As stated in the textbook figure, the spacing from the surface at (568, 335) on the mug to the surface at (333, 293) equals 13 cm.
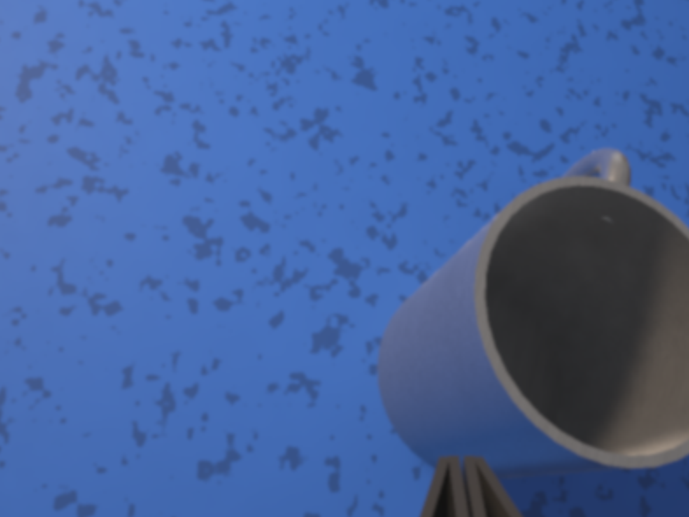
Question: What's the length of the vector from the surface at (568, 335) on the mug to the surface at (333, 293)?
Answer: 13 cm

